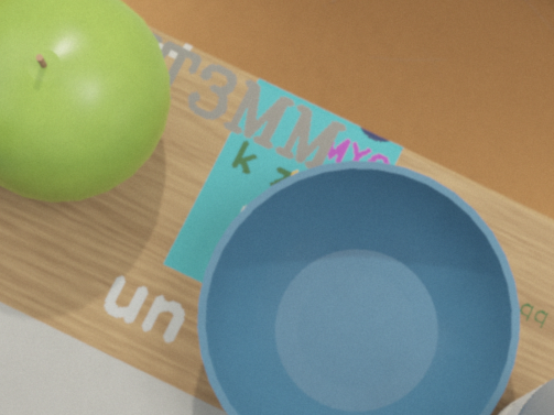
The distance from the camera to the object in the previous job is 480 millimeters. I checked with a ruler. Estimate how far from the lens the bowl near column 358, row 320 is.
Roughly 665 millimeters from the viewpoint.
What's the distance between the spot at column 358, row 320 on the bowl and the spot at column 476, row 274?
Straight line: 51 millimeters.
